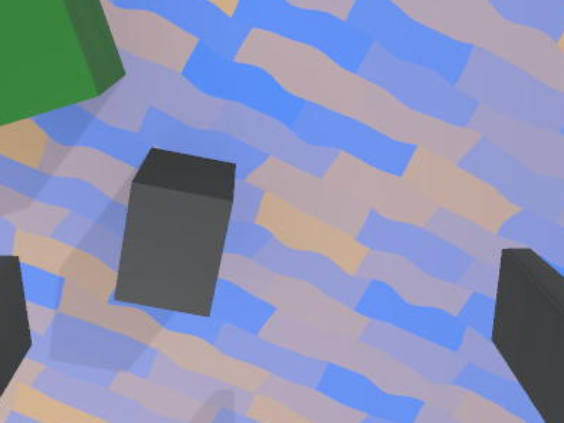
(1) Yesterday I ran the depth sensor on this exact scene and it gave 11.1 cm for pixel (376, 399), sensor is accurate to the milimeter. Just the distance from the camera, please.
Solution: 11.1 cm.
